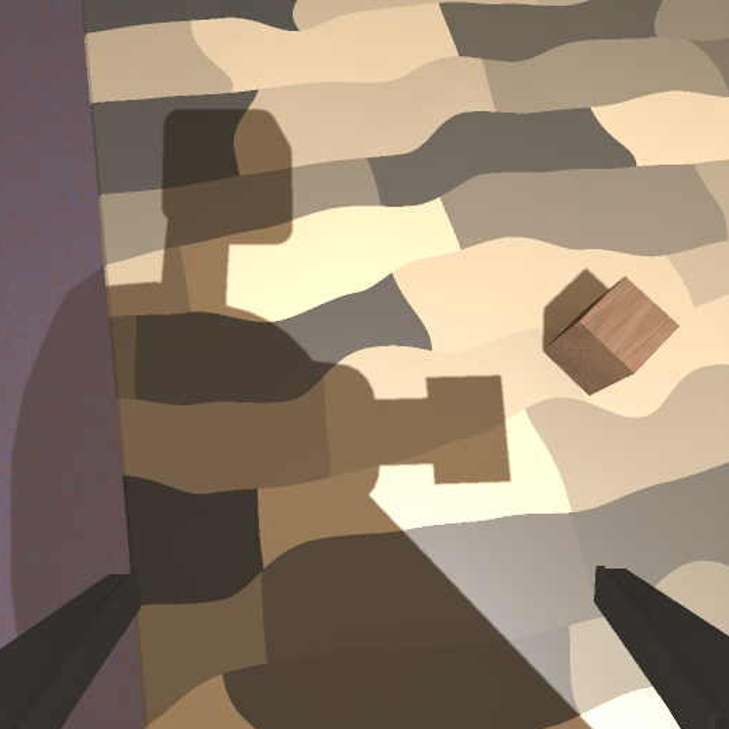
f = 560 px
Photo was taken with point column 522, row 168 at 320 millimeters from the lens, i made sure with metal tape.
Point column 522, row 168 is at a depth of 320 millimeters.
